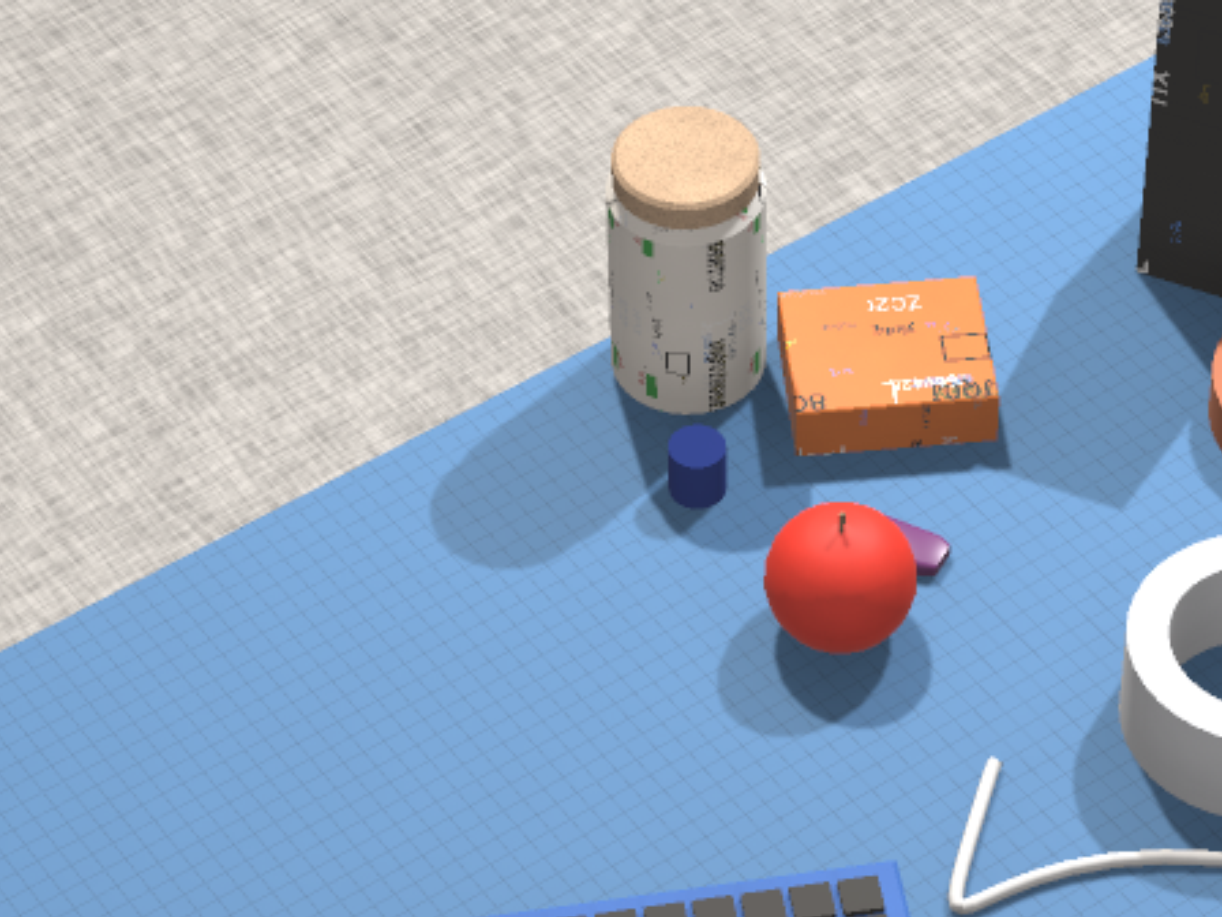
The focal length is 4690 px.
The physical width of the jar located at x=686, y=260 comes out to 0.06 m.
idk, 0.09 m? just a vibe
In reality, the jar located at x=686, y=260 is 0.06 m wide.
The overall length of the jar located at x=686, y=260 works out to 0.13 m.
